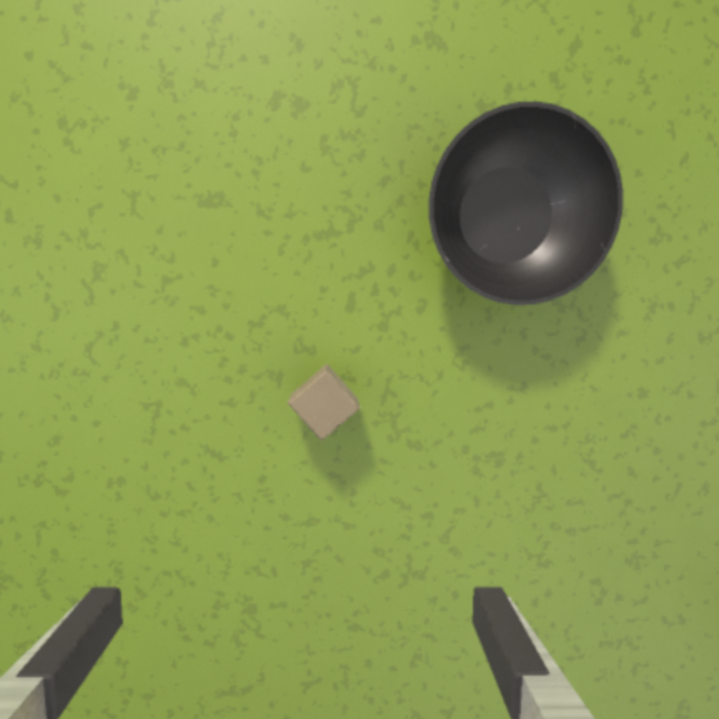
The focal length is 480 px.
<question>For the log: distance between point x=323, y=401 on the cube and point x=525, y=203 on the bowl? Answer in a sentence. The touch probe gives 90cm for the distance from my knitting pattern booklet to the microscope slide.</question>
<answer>I'd say 19.1cm.</answer>
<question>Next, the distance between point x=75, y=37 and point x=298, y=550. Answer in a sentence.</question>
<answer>The distance is about 37.7cm.</answer>
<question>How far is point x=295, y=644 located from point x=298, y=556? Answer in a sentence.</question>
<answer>They're about 7.3cm apart.</answer>
